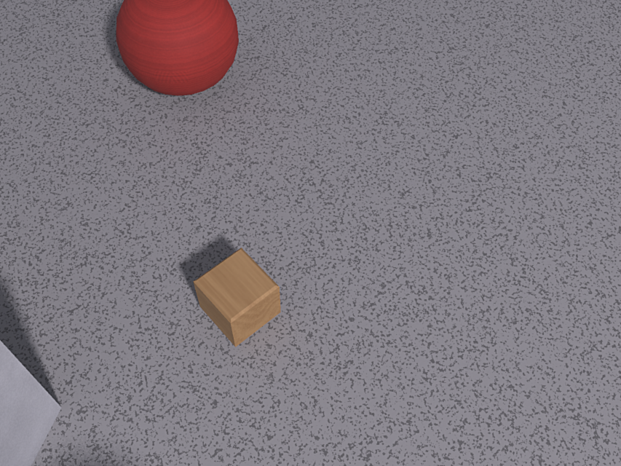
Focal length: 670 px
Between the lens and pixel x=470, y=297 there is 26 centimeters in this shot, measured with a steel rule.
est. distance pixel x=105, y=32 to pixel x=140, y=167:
9 centimeters
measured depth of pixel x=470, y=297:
26 centimeters
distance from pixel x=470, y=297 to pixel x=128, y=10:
19 centimeters
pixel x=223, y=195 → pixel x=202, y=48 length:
6 centimeters
